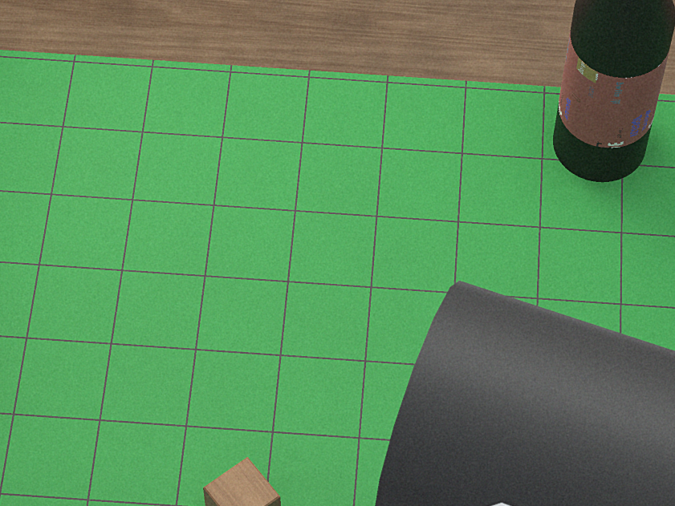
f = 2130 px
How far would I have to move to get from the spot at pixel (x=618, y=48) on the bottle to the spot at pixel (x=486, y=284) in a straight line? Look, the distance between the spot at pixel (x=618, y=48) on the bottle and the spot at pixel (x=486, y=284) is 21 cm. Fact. 21 cm.
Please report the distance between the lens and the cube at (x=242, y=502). Approx. 144 cm.
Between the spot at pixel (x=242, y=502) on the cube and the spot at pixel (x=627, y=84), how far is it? Approx. 40 cm.
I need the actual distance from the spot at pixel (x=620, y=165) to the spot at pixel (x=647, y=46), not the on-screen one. Approx. 15 cm.
